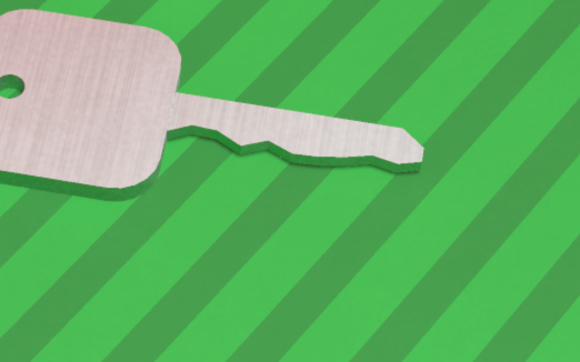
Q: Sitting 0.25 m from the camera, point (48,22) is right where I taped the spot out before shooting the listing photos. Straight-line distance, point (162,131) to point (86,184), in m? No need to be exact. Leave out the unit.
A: 0.01
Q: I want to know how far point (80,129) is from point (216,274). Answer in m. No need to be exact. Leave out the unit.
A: 0.02
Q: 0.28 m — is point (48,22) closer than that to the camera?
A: yes
